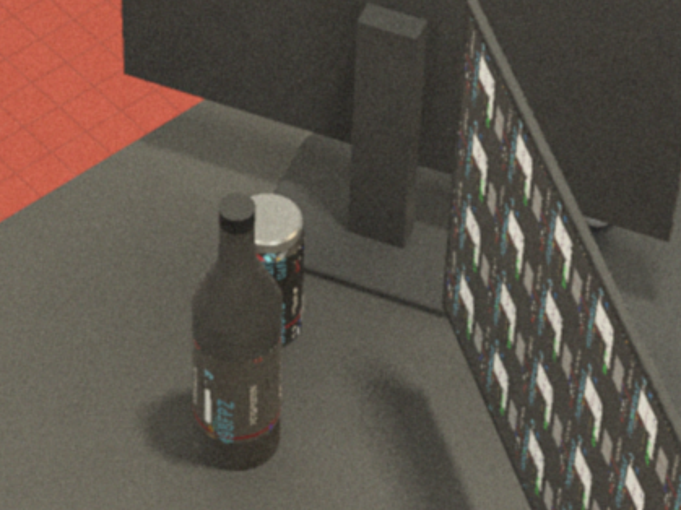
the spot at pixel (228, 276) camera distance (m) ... 2.45
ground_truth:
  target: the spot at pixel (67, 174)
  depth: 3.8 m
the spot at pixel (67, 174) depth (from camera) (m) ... 3.8
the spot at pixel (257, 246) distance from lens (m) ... 2.57
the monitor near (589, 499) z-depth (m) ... 2.23
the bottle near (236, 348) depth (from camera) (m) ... 2.46
